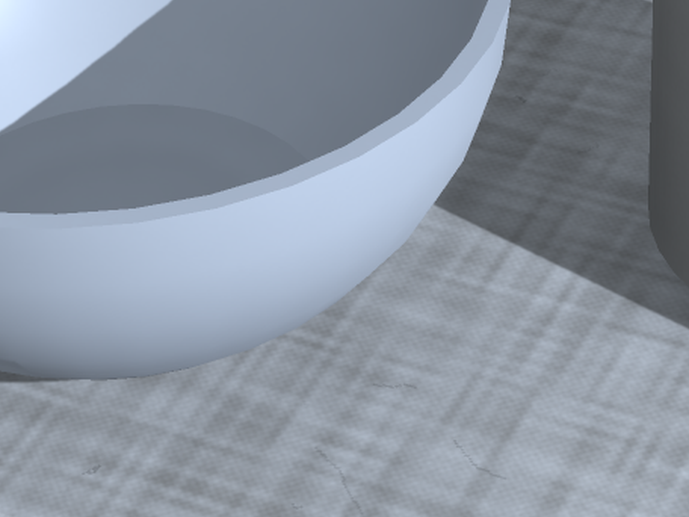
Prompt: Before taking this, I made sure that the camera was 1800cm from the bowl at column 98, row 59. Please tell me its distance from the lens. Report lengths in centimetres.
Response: 1800cm can't be right. It looks like about 46.9cm.

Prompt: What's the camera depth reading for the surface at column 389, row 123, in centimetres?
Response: 38.5cm

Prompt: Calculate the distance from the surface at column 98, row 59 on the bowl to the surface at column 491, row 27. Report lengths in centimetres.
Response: 9cm

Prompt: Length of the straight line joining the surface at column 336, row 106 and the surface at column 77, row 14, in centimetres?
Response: 4.6cm

